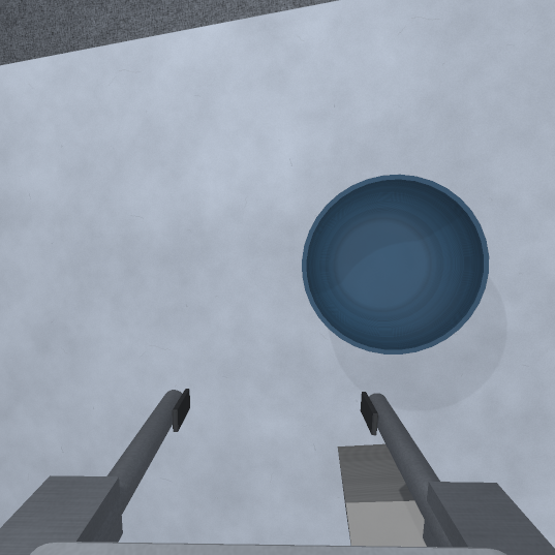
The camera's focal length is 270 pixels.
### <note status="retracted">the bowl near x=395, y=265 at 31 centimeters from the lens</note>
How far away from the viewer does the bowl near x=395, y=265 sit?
19.5 centimeters

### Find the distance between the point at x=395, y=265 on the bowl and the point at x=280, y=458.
17.5 centimeters

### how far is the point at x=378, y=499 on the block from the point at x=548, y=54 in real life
30.5 centimeters

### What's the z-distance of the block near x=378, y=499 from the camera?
16.4 centimeters

